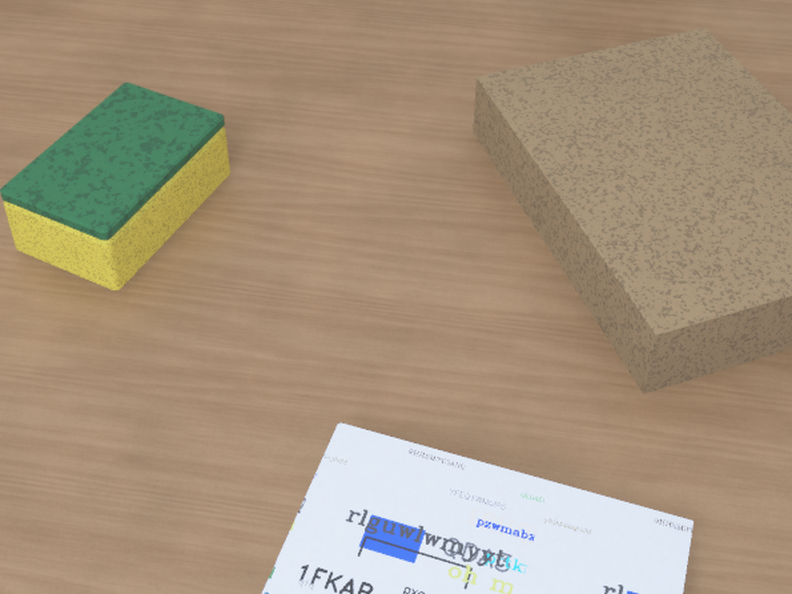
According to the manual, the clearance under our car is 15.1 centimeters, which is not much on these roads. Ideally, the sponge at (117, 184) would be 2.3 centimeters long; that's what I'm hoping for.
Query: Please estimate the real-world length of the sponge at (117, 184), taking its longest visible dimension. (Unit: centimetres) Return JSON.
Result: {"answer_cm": 9.2}
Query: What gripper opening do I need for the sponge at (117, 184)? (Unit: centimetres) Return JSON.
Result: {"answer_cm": 6.3}
